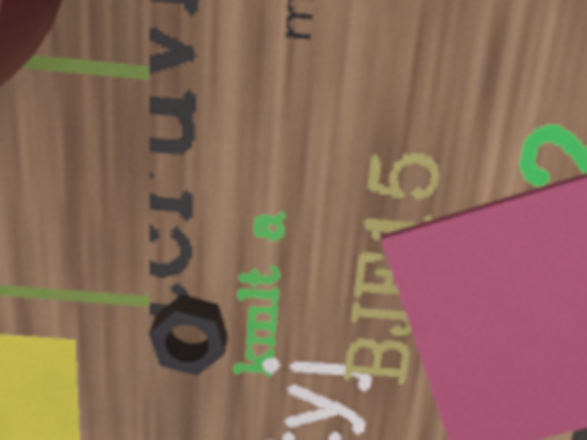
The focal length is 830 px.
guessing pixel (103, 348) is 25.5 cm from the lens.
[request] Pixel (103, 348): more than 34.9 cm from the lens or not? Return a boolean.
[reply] False
